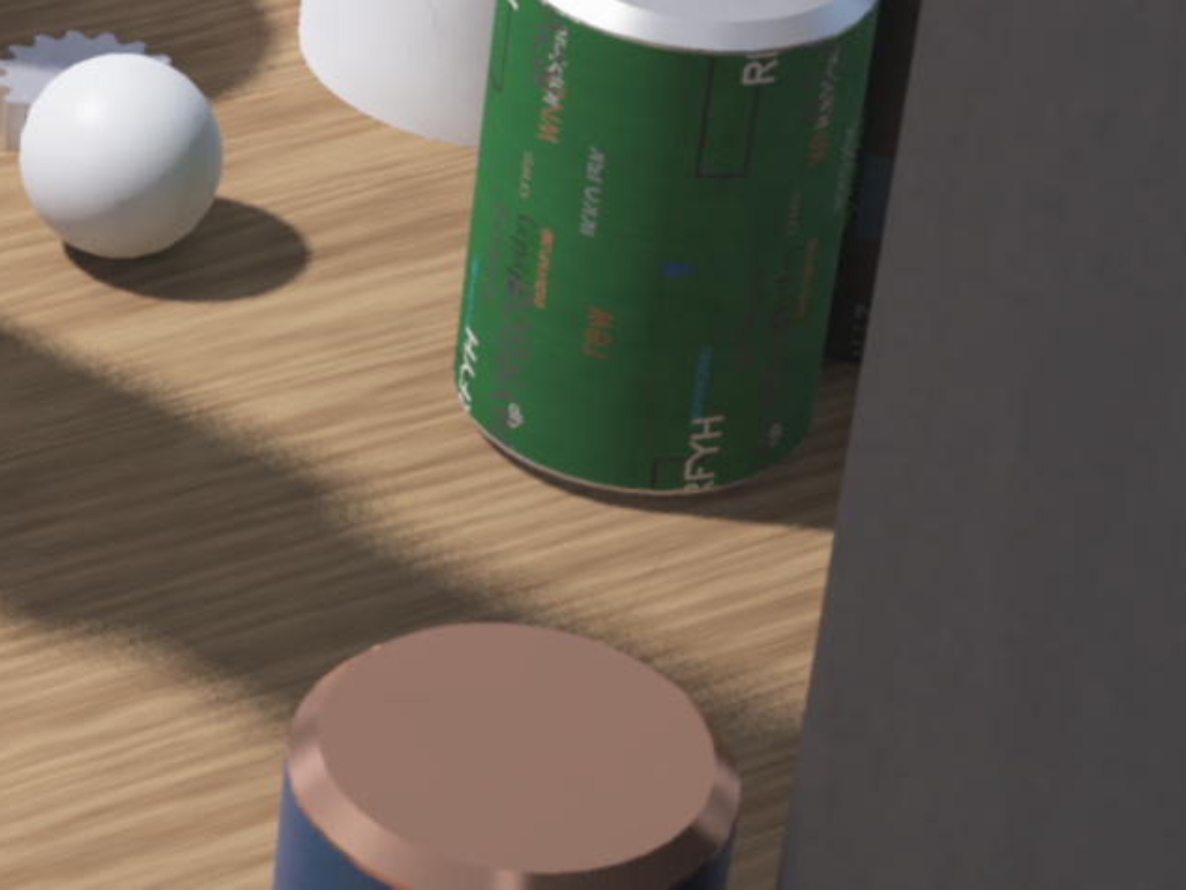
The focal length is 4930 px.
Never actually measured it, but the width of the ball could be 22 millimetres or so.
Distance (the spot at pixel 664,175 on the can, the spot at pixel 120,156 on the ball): 131 millimetres
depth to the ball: 1016 millimetres
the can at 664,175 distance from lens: 940 millimetres
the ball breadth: 42 millimetres
